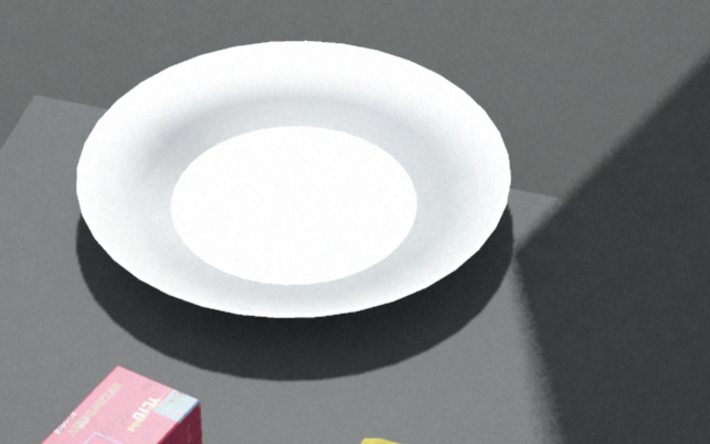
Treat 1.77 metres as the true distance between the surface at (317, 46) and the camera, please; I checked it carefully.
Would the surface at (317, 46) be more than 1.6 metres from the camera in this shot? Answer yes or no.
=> yes
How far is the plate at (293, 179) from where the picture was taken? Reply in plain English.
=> That's 1.72 metres.
